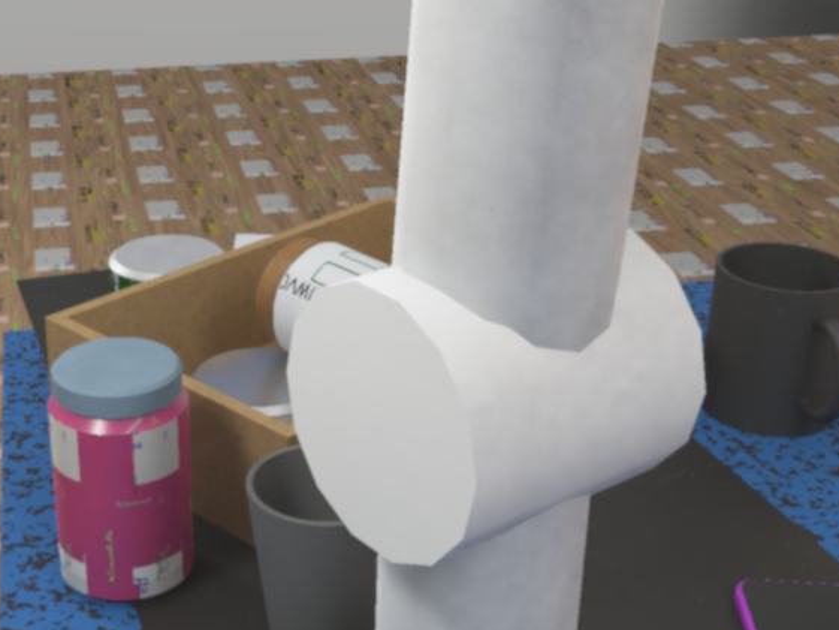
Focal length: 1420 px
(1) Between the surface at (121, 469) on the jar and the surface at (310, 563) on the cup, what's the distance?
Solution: The segment joining the surface at (121, 469) on the jar and the surface at (310, 563) on the cup has a length of 101mm.
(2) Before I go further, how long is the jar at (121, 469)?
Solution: The overall length of the jar at (121, 469) works out to 126mm.
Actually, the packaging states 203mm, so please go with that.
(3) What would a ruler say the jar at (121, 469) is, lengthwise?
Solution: The span of the jar at (121, 469) along its longest direction is 203mm.
